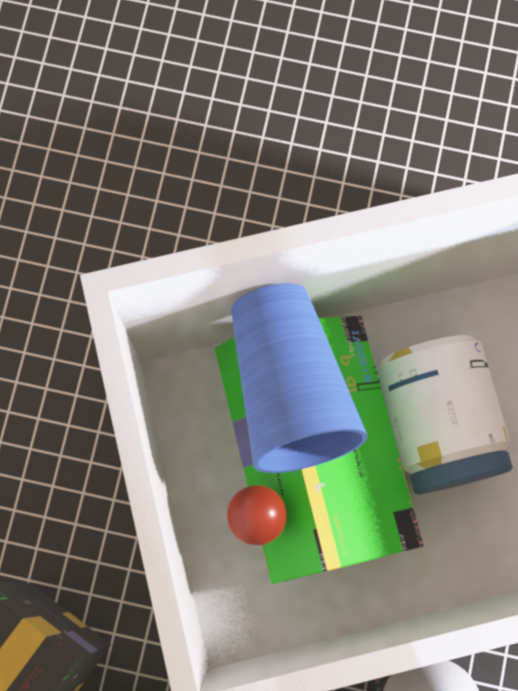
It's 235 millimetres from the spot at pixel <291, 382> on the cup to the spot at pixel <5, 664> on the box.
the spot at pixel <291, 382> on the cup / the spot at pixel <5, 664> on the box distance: 235 millimetres
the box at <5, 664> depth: 668 millimetres
